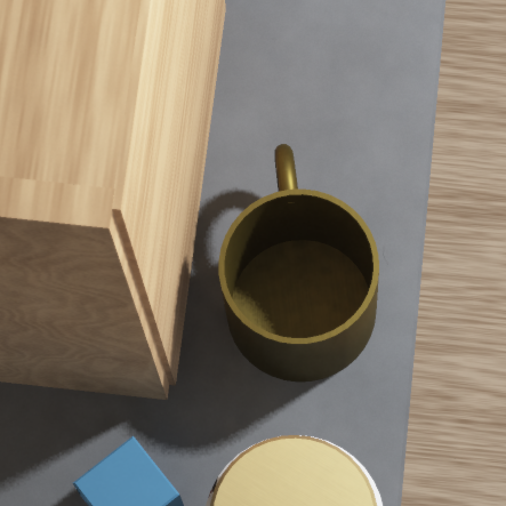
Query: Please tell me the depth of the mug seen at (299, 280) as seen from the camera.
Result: It's 1264 millimeters away.
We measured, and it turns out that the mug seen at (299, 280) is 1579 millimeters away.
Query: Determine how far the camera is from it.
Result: It's 1579 millimeters away.
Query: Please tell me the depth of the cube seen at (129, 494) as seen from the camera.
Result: 1494 millimeters.
